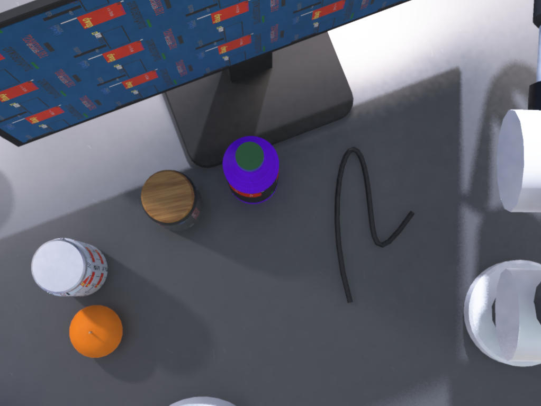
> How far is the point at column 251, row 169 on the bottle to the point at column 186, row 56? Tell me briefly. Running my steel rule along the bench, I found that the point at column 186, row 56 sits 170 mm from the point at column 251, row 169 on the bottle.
Straight line: 170 mm.
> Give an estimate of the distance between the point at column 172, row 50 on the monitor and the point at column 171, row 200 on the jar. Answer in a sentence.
I get 251 mm.
